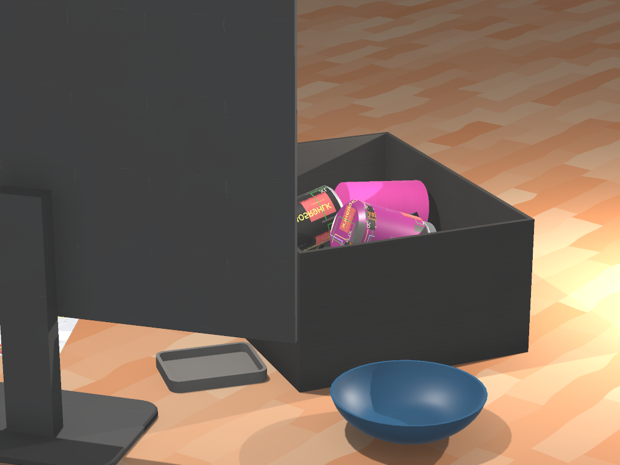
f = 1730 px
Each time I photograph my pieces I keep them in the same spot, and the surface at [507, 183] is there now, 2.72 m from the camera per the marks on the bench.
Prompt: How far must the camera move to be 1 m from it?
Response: 1.72 m.

